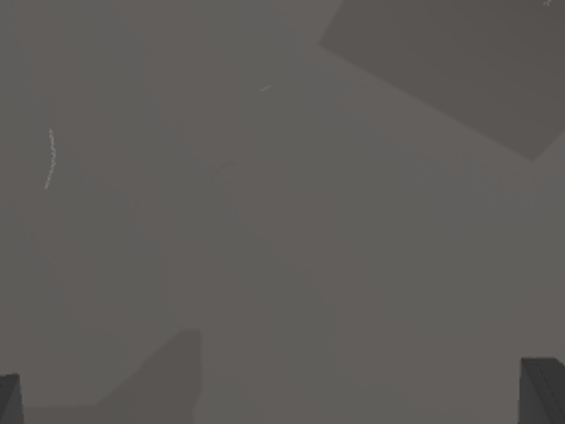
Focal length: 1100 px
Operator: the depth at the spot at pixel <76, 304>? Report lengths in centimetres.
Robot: 27.1
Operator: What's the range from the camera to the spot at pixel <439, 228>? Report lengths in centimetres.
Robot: 26.7
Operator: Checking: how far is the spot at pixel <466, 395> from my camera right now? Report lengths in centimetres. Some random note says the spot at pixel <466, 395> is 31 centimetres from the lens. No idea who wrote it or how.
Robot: 28.5
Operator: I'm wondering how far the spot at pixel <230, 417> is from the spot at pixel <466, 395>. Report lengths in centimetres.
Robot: 6
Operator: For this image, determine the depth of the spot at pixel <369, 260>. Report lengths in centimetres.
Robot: 26.9
